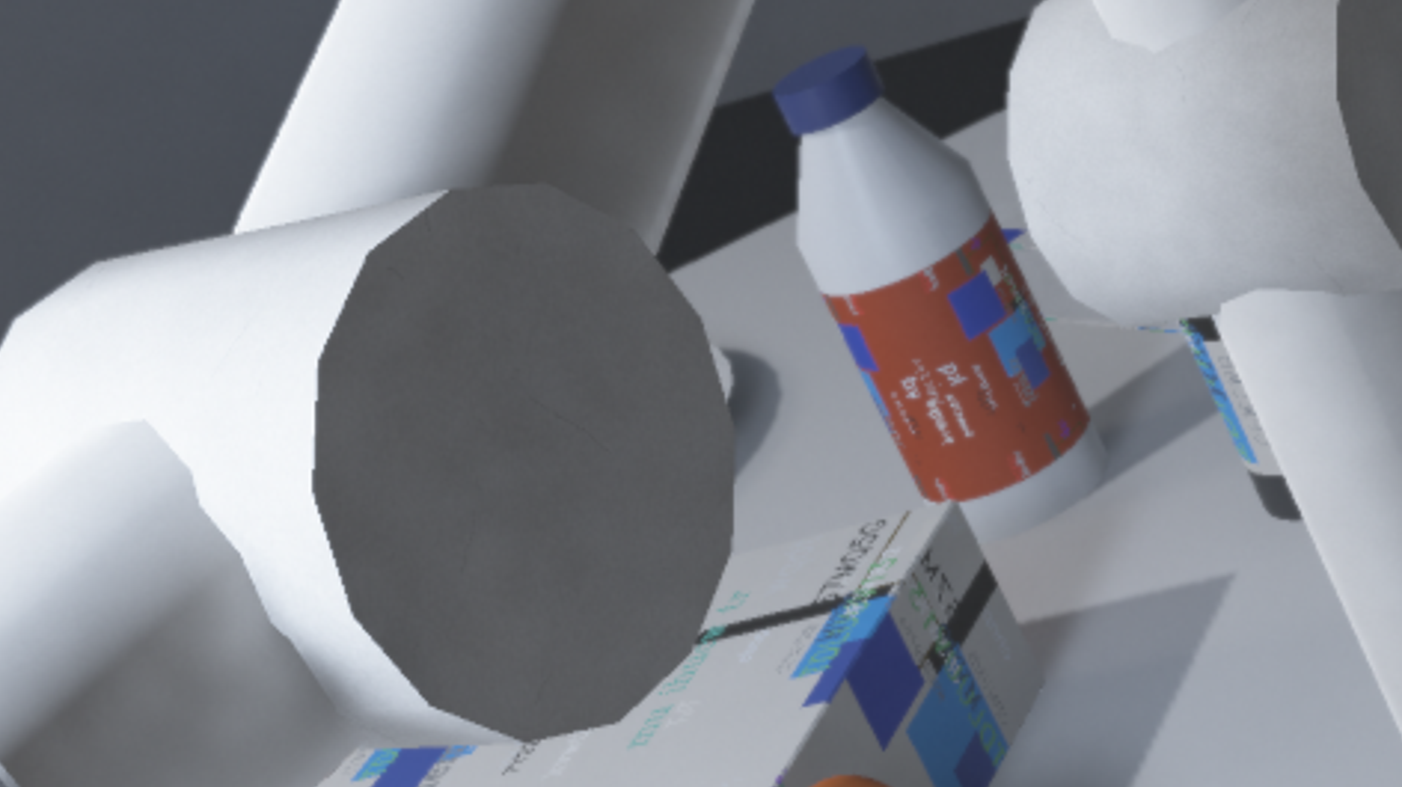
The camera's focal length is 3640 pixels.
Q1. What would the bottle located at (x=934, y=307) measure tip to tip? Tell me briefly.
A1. Looks like 15.3 cm.

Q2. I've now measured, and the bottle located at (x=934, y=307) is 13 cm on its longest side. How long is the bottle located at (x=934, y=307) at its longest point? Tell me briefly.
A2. It's 13 cm.

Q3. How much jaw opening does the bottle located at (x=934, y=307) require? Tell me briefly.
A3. 4.7 cm

